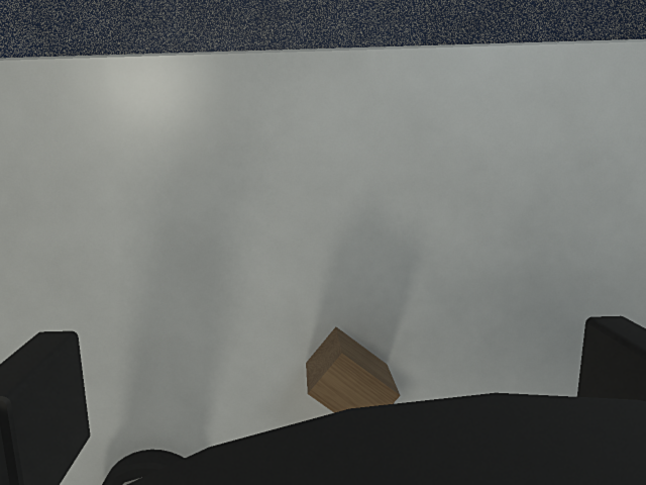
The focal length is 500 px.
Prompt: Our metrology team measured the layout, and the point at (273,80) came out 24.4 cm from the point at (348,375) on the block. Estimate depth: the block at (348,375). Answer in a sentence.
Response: Seen from the camera, the block at (348,375) lies at a depth of 39.3 cm.

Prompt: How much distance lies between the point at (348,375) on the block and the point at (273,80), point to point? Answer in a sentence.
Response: The direct distance between the point at (348,375) on the block and the point at (273,80) works out to 24.4 cm.

